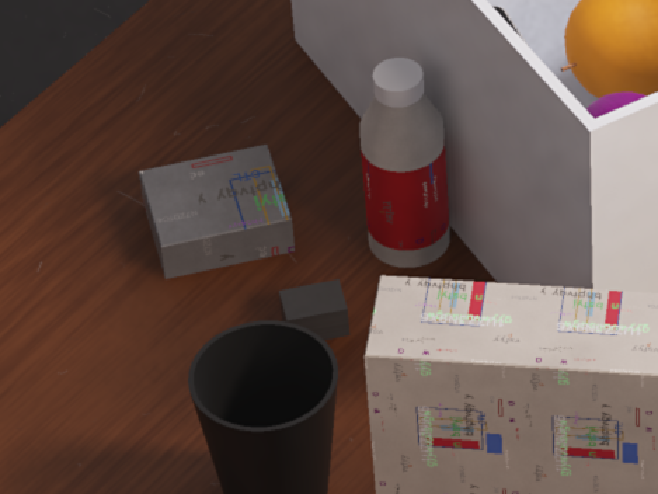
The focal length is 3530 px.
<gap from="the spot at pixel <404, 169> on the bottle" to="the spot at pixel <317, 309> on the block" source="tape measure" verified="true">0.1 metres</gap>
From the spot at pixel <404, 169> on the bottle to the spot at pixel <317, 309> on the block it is 0.1 metres.
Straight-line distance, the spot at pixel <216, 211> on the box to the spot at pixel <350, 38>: 0.15 metres.
